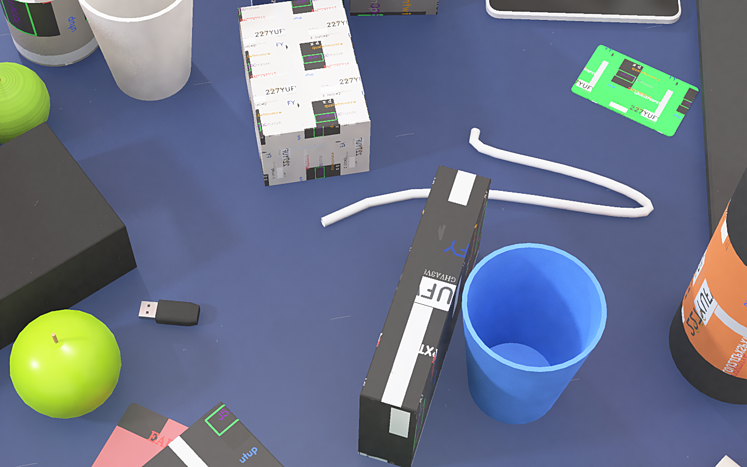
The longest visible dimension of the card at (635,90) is 0.085 m.
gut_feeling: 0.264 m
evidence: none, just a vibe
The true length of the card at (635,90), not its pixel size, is 0.085 m.
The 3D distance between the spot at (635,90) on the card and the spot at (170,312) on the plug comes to 0.399 m.
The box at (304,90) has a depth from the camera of 0.912 m.
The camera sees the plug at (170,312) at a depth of 0.88 m.
